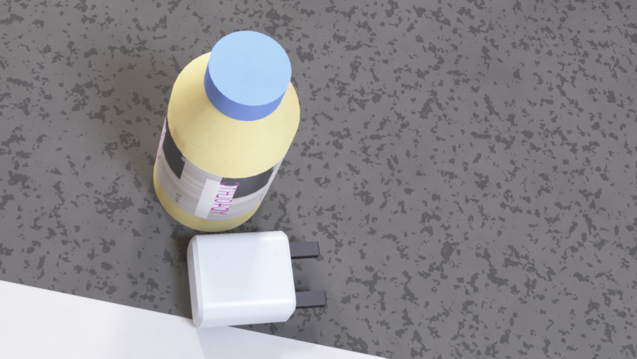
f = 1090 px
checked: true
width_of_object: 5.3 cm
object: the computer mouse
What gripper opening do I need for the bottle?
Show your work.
Depth: about 41.6 cm
Endpoints: (165, 115), (289, 146)
Size in the image = sqrt((289 - 165)^2 + (146 - 115)^2) = 128 px
Real size = depth * size in the image / focal length = 41.6 * 128 / 1090 = 4.9 cm
